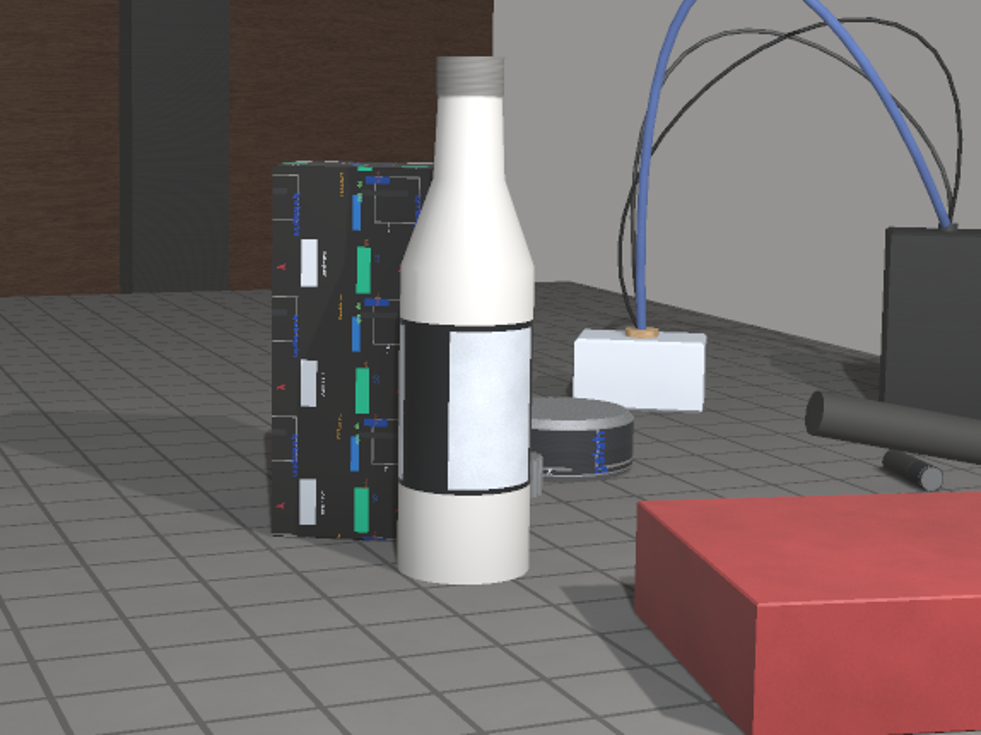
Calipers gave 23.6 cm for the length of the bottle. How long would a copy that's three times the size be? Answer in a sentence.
That would be 70.8 cm.
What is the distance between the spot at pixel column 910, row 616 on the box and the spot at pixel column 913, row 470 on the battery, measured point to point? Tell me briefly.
Straight line: 41.2 cm.
